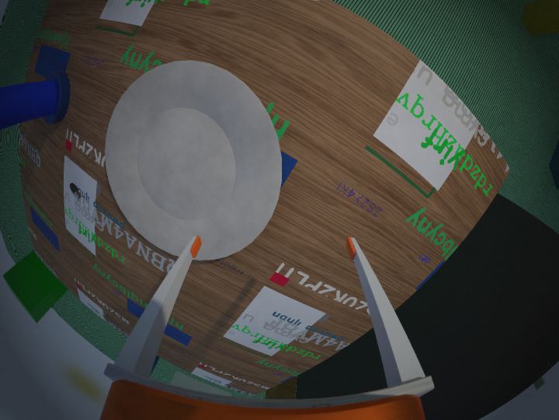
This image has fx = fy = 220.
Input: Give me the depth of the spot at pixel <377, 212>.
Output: about 22.4 cm
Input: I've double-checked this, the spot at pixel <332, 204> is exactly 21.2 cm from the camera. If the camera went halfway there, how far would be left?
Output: 10.6 cm
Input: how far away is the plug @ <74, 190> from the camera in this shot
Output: about 23.6 cm
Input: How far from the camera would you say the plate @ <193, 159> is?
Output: about 20.5 cm
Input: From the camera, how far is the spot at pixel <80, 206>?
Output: about 25.7 cm
